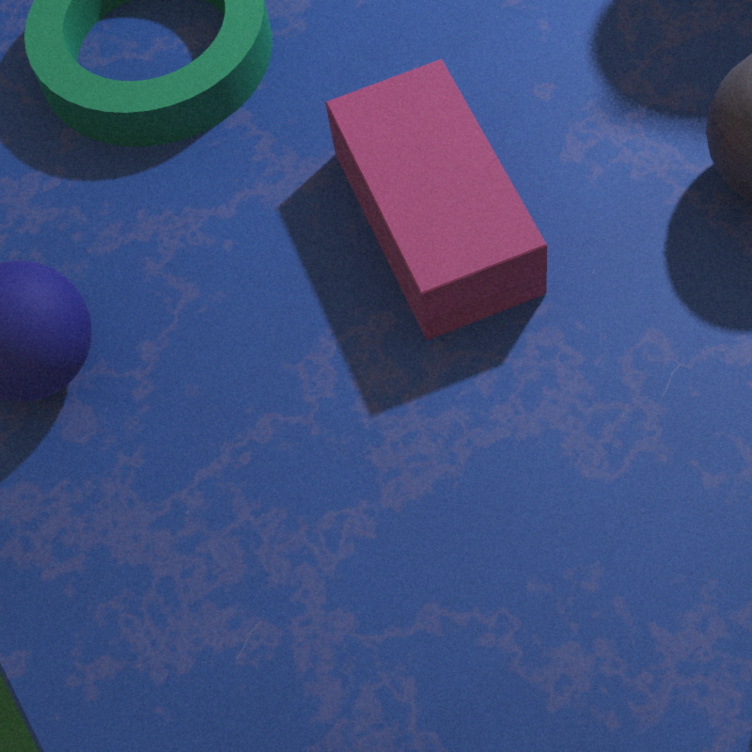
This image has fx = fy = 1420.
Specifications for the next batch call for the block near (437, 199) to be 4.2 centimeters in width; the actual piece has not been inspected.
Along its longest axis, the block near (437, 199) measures 11.2 centimeters.
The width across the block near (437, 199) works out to 5.8 centimeters.
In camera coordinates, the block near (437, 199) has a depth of 56.9 centimeters.
